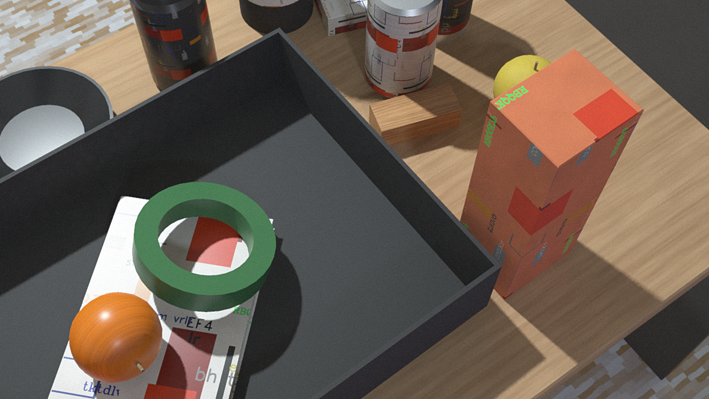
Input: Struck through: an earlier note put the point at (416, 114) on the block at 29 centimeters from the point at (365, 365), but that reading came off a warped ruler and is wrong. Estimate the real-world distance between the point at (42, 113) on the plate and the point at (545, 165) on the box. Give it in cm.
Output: 49.3
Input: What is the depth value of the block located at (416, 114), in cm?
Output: 77.4
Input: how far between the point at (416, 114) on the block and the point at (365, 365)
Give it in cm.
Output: 26.6
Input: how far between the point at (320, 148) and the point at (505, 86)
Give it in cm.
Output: 17.8
